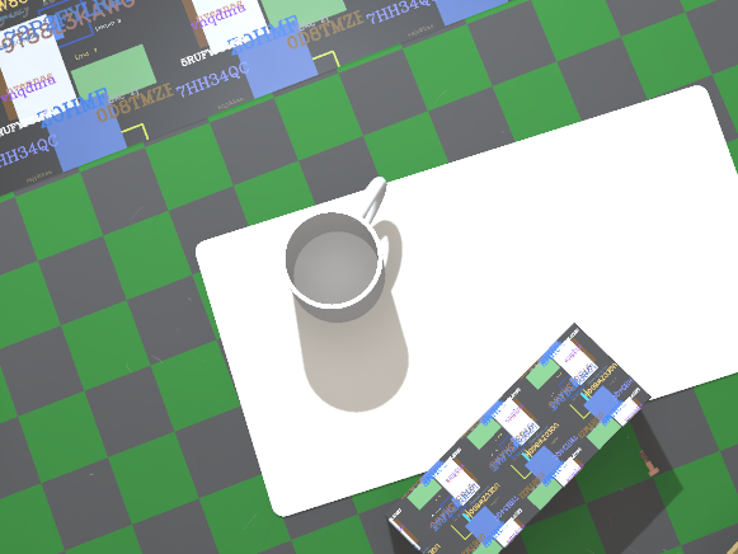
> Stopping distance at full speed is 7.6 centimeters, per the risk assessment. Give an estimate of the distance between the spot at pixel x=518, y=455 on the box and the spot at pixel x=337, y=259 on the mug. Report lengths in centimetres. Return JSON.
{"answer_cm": 20.3}
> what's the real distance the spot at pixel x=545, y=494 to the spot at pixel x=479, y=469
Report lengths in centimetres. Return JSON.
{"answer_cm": 4.7}
